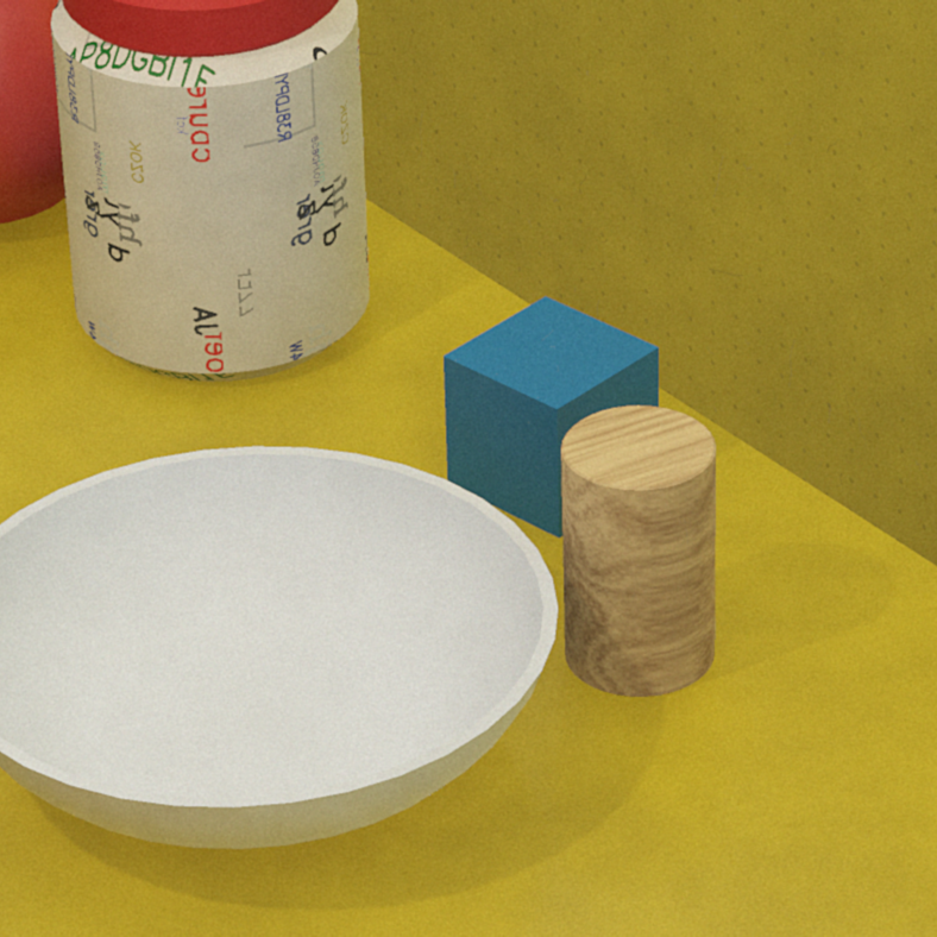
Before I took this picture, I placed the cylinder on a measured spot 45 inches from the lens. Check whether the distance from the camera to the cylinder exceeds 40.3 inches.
yes

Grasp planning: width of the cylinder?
1.5 inches

